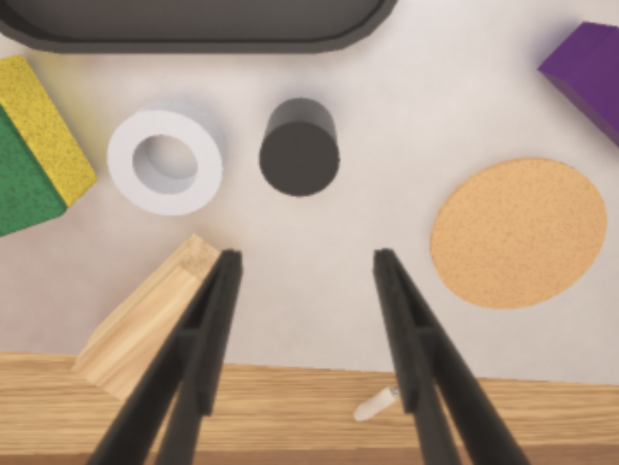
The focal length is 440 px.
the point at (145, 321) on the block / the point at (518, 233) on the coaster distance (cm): 21.2
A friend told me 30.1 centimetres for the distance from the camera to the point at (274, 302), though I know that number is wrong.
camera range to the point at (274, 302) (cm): 28.5
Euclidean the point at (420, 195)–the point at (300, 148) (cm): 8.8
